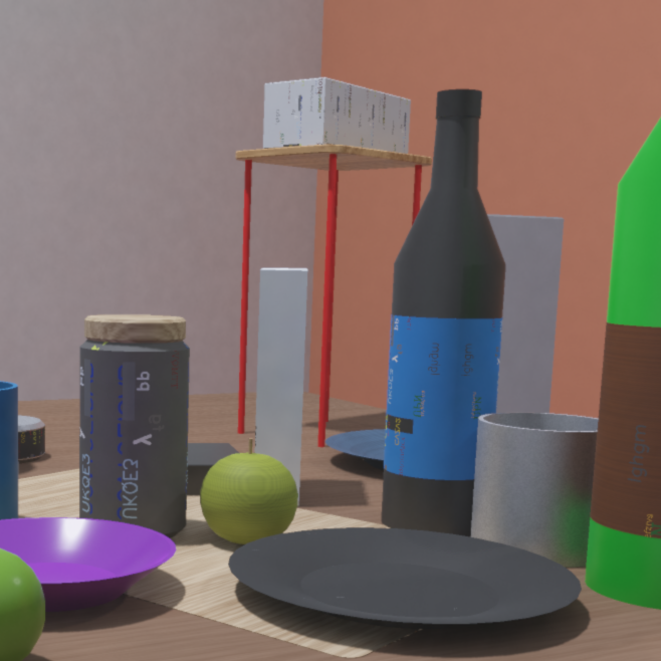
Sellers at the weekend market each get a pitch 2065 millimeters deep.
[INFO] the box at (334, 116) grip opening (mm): 61
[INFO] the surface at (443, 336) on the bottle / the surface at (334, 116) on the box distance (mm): 432
